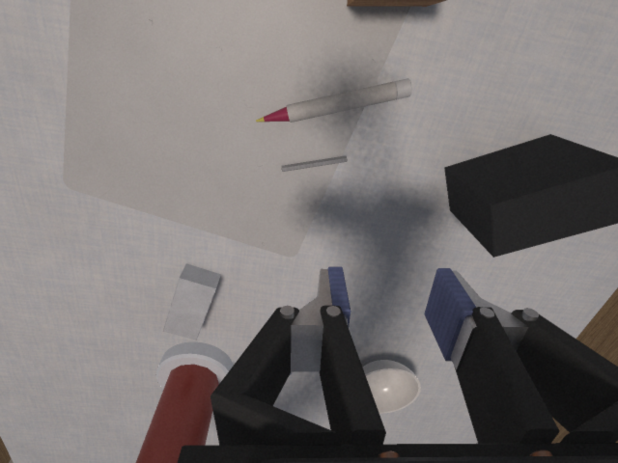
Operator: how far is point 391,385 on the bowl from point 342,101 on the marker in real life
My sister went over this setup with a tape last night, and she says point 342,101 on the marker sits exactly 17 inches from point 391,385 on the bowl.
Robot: 17 inches
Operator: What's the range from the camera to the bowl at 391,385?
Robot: approximately 20.2 inches
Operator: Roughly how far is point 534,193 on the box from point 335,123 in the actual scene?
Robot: approximately 7.1 inches
